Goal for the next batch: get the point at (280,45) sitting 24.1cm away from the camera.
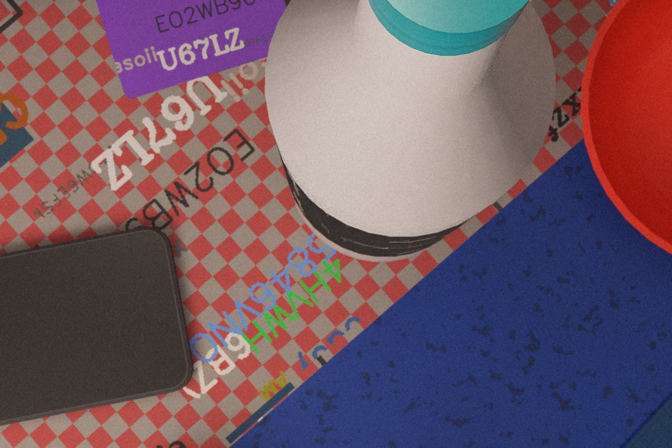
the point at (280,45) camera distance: 30.3cm
